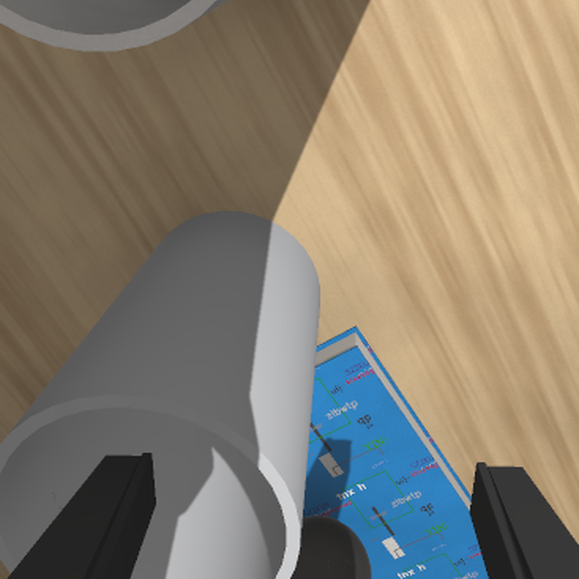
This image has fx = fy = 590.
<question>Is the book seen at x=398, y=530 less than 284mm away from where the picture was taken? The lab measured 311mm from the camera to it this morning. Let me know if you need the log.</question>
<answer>No</answer>
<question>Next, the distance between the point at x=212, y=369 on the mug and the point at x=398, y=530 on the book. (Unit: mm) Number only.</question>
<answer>198</answer>
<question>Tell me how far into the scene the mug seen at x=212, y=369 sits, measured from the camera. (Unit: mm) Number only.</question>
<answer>158</answer>
